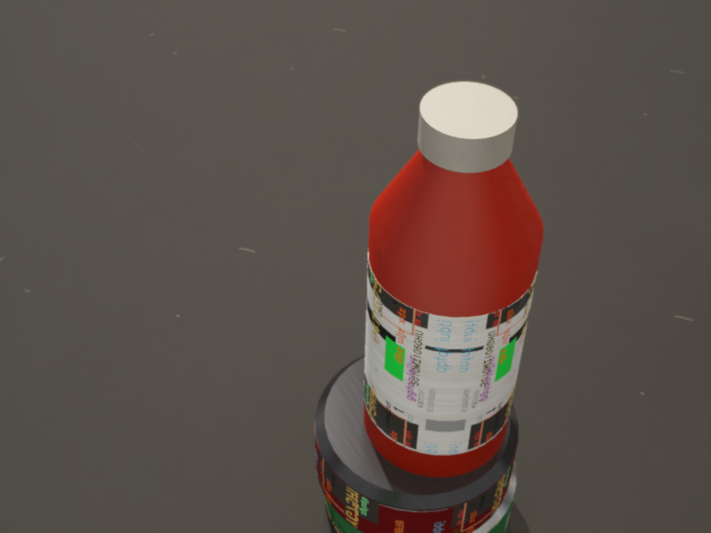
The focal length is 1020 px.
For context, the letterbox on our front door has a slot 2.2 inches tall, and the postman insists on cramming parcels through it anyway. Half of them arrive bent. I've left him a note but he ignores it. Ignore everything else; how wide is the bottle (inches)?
2.2 inches
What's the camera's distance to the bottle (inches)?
12.8 inches
